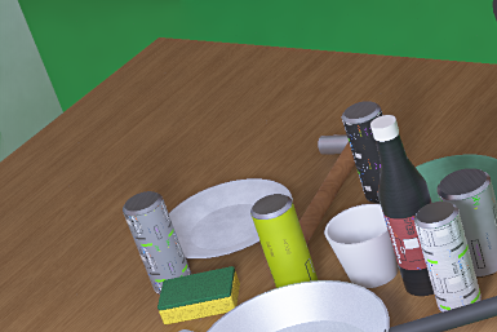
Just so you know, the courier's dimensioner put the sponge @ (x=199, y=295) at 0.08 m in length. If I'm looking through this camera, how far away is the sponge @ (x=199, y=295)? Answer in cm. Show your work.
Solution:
Physical size ≈ 8.0 cm (as stated)
Edge pixels: (158, 303), (239, 287)
Apparent size = √((239 - 158)² + (303 - 287)²) = 83 px
Focal length ≈ 1600 px
Depth = focal length × physical size / apparent size = 1600 × 8.0 / 83 = 154.2 cm
